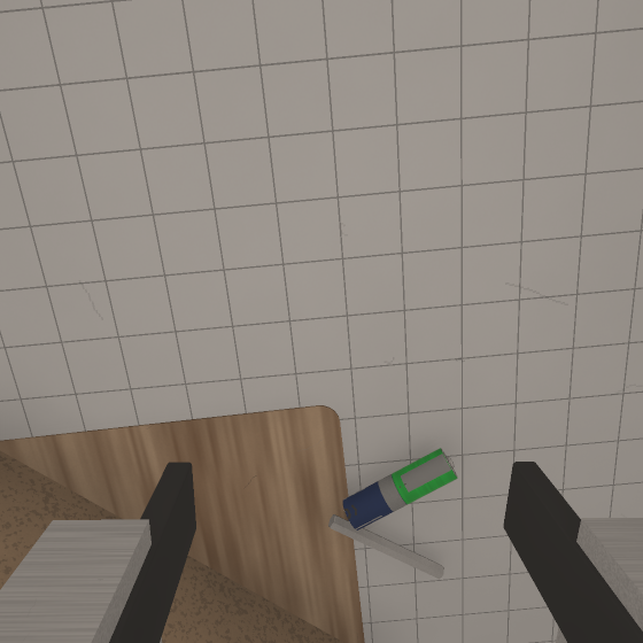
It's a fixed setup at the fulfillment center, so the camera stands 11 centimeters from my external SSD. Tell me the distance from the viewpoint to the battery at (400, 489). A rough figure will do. The camera sees the battery at (400, 489) at a depth of 20 centimeters.
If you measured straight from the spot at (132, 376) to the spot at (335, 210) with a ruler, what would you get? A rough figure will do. The 3D distance between the spot at (132, 376) and the spot at (335, 210) comes to 11 centimeters.
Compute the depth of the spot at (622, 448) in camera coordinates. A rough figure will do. Relative to the camera, the spot at (622, 448) sits at a depth of 21 centimeters.
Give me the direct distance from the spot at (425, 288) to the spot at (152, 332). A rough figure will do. In the real scene, the spot at (425, 288) and the spot at (152, 332) are separated by 11 centimeters, point to point.
